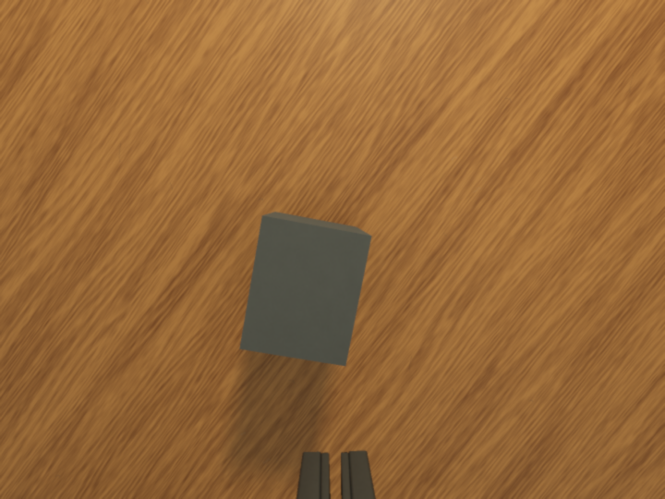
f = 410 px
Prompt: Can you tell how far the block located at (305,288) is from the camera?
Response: The z-distance from the camera to the block located at (305,288) is 18.2 cm.

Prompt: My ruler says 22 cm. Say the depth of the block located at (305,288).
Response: Seen from the camera, the block located at (305,288) lies at a depth of 22 cm.

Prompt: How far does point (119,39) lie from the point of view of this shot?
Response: Point (119,39) has a depth from the camera of 27.3 cm.

